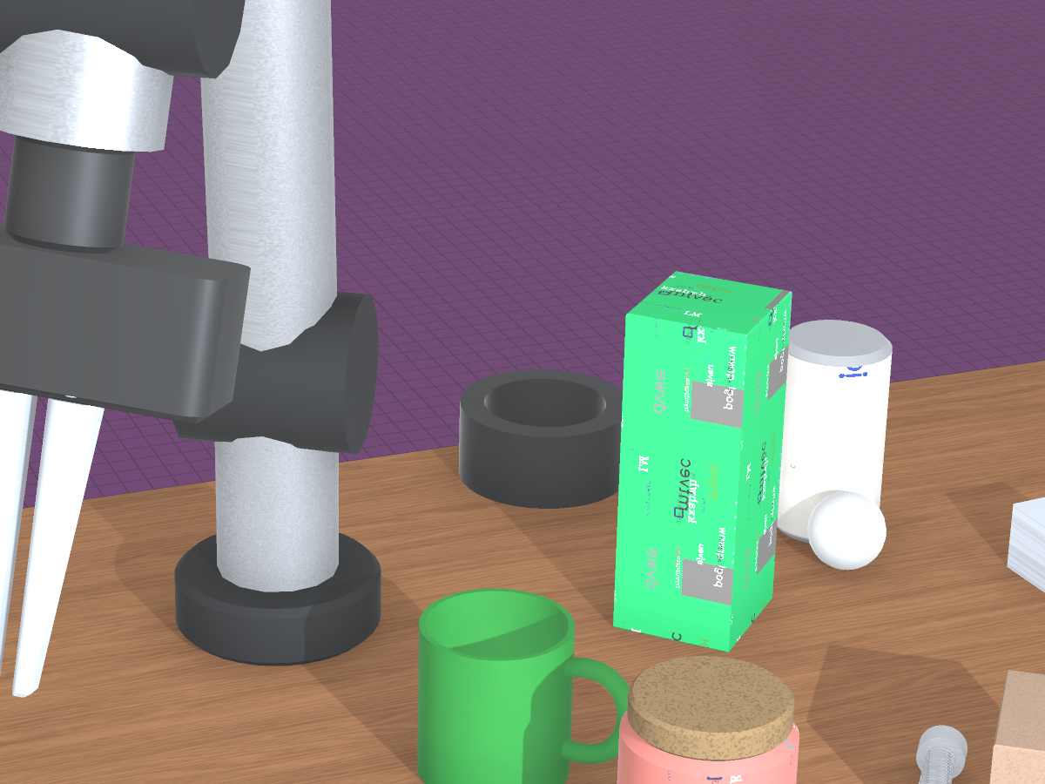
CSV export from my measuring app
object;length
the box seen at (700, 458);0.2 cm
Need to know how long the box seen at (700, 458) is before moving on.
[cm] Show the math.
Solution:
0.2 cm can't be right, so I'll go by the picture.
Depth ≈ 162.0 cm
Edge pixels: (687, 643), (710, 277)
Size in pixels = √((710 − 687)² + (643 − 277)²) = 367 px
Focal length ≈ 2920 px
Actual size = depth × size in pixels / focal length = 162.0 × 367 / 2920 = 20.4 cm
